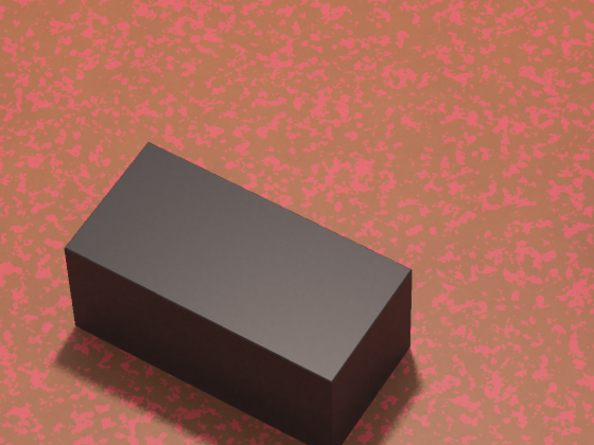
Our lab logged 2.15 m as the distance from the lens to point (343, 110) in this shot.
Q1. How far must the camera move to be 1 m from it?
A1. 1.15 m

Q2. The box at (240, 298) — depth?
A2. roughly 1.94 m

